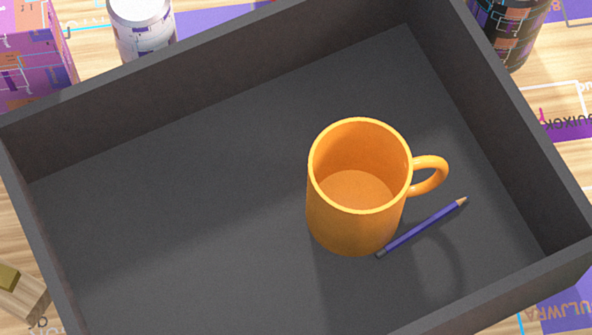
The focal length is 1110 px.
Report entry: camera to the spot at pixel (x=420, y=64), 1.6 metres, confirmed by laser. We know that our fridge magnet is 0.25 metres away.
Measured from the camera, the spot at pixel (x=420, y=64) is 1.6 metres away.
